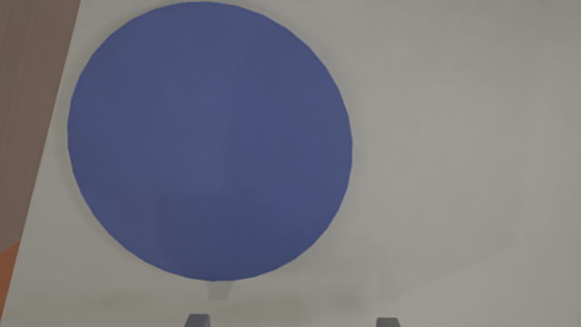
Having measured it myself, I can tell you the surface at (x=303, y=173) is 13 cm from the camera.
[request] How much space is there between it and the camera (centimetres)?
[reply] 13 cm
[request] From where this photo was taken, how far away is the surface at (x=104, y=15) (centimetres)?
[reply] approximately 12.1 cm
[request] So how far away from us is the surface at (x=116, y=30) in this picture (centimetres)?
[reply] approximately 11.8 cm
